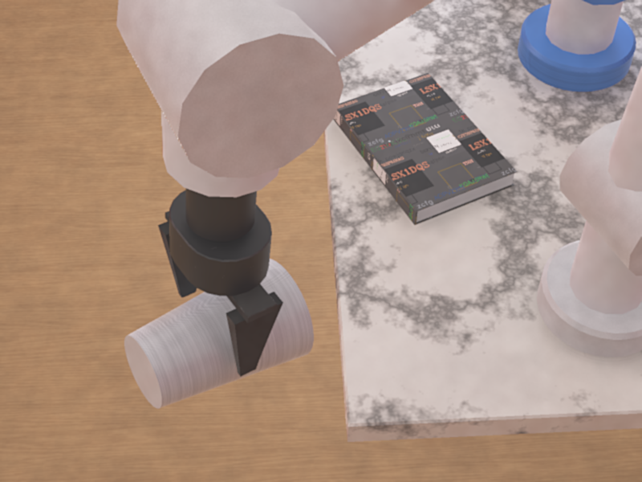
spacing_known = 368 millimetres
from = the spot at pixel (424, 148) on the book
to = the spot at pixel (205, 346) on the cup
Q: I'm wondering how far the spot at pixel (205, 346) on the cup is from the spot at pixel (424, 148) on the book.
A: 368 millimetres.
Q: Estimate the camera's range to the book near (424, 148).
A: 829 millimetres.
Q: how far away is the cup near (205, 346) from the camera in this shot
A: 520 millimetres.
